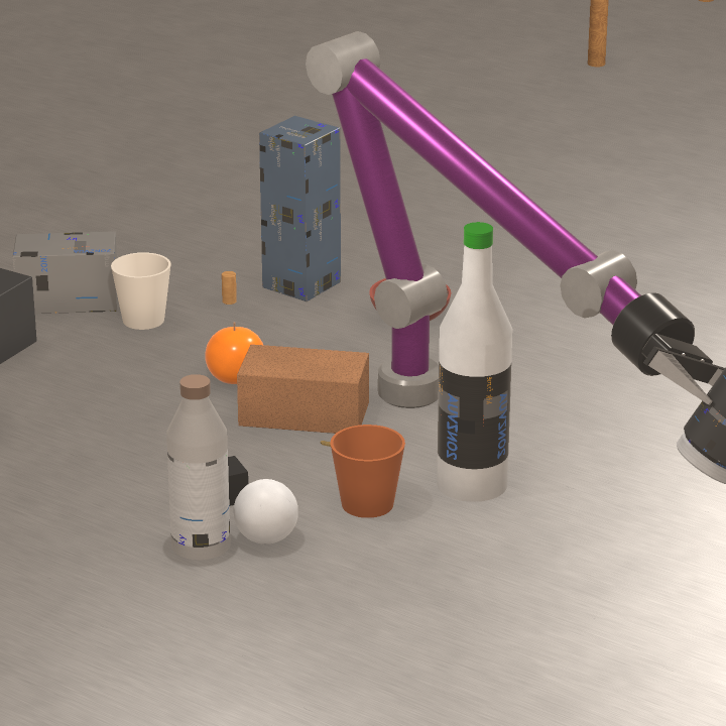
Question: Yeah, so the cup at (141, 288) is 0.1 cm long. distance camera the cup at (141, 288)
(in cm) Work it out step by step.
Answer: 0.1 cm can't be right, so I'll go by the picture.
Actual size: about 9.7 cm
Endpoints: (140, 253), (140, 329)
Size in the image = 329 - 253 = 76 px
Focal length: about 2340 px
Depth = focal length * actual size / size in the image = 2340 * 9.7 / 76 = 298.7 cm
